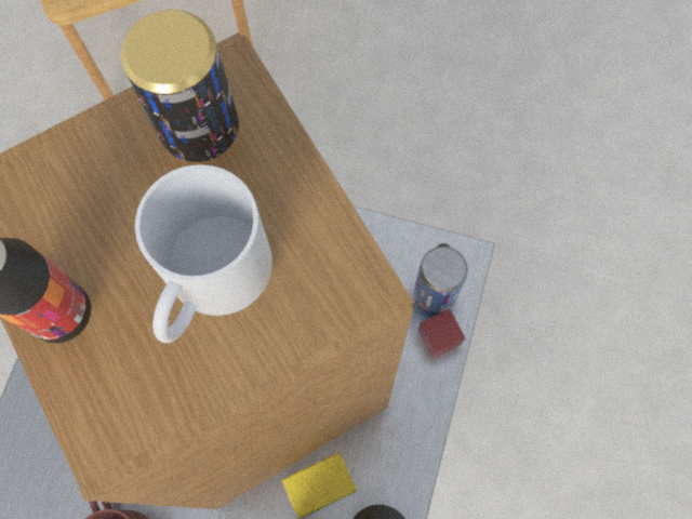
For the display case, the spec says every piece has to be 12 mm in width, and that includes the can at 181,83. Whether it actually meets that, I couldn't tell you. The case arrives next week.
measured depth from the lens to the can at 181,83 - 555 mm
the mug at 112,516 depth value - 1136 mm
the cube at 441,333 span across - 54 mm
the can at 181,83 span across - 63 mm
